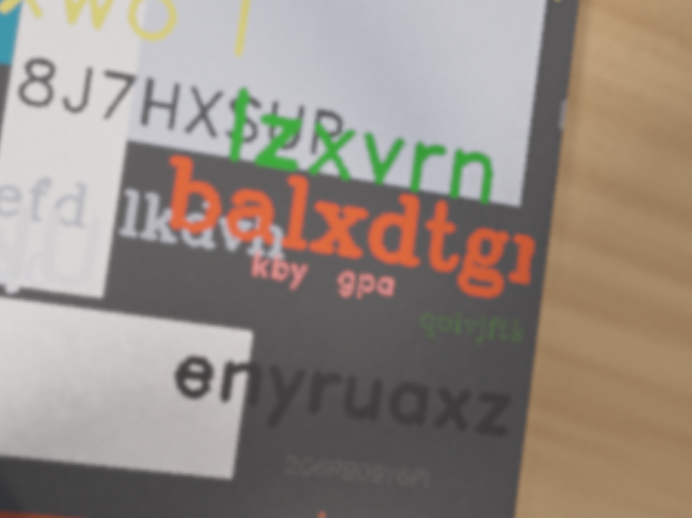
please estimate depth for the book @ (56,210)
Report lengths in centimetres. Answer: 13.6 centimetres.
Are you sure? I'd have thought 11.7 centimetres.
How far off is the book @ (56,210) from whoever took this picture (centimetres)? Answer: 13.6 centimetres.
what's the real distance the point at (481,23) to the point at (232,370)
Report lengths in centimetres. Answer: 5.9 centimetres.
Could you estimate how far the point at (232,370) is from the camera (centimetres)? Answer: 14.2 centimetres.
